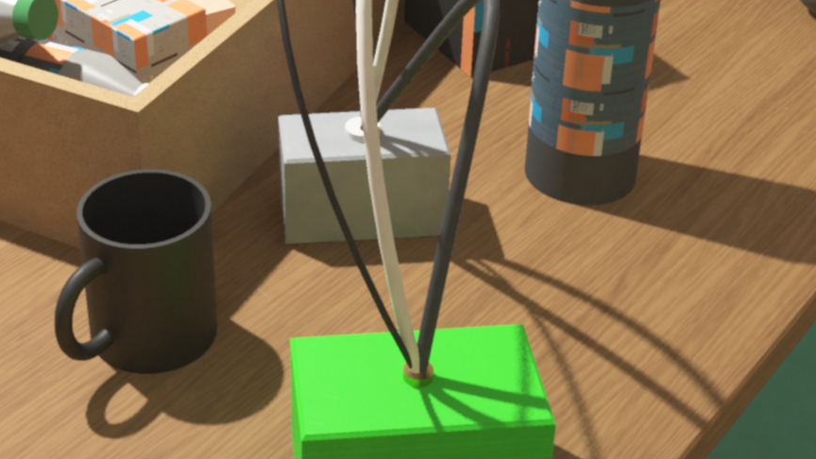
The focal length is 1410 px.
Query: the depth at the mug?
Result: 772 mm
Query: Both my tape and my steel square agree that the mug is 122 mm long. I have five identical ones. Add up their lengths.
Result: 610 mm
